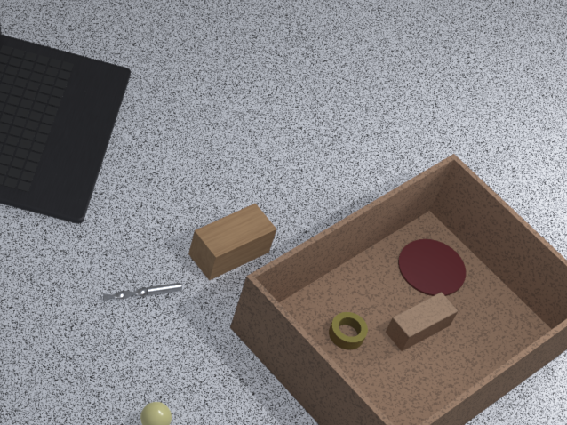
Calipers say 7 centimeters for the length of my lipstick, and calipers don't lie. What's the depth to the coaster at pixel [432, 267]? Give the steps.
True size: about 10.0 cm
Edge pixels: (401, 252), (463, 283)
Apparent size = sqrt((463 - 401)^2 + (283 - 252)^2) = 69 px
Focal length: about 1370 px
Distance from the camera = focal length * true size / apparent size = 1370 * 10.0 / 69 = 198.6 cm
